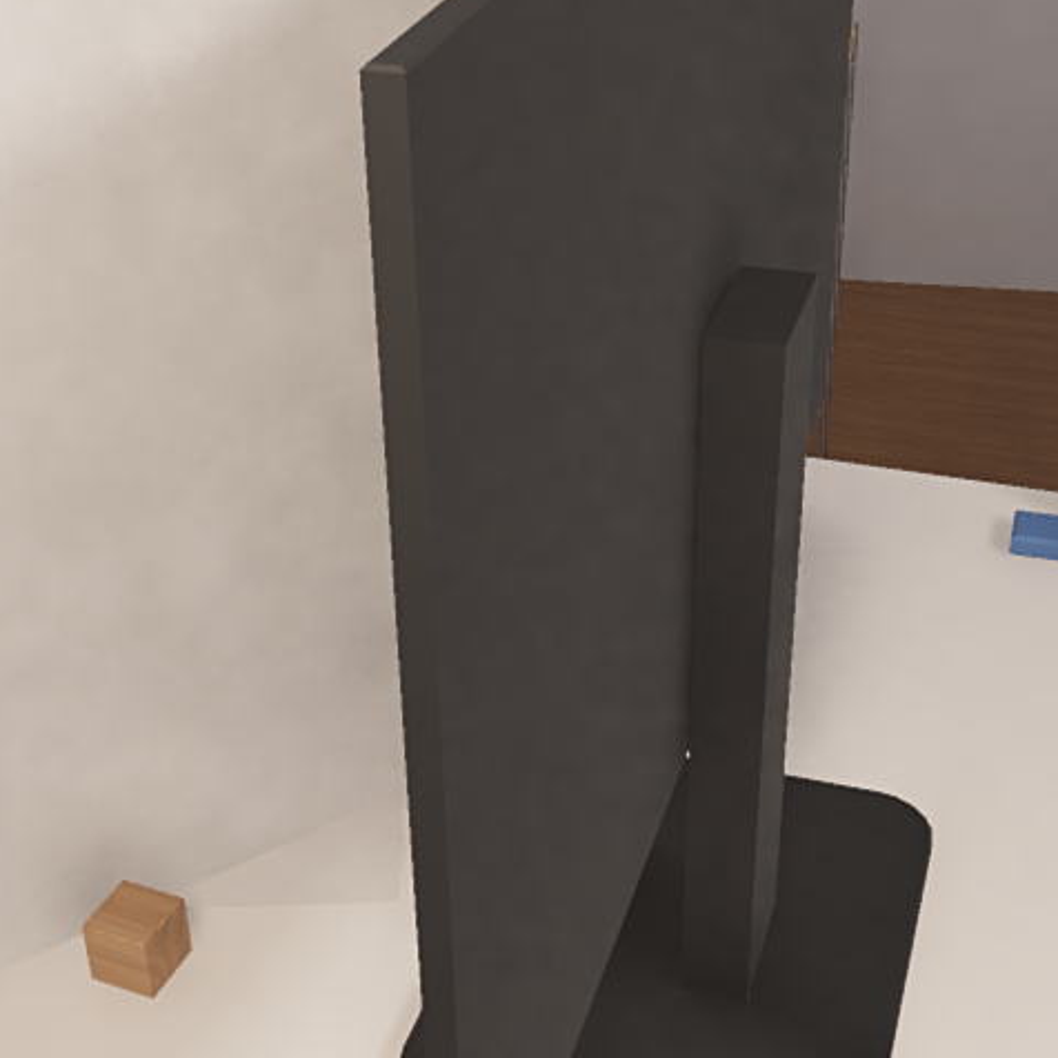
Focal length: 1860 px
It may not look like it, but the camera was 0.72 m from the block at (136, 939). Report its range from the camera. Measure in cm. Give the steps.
Depth = 72.0 cm, as given
So the depth is 72.0 cm.
